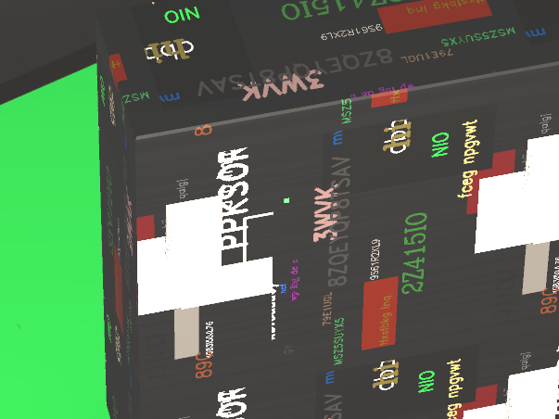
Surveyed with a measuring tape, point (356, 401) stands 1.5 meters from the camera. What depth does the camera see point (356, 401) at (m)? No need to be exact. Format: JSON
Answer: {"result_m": 1.5}
